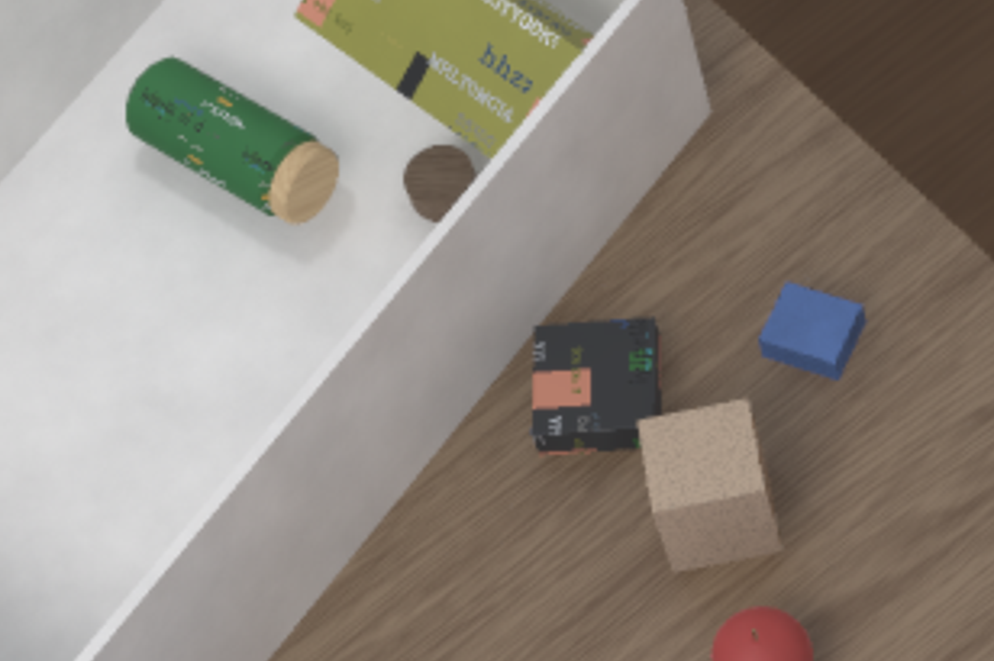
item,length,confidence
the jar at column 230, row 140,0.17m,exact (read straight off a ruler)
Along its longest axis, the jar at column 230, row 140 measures 0.17m.
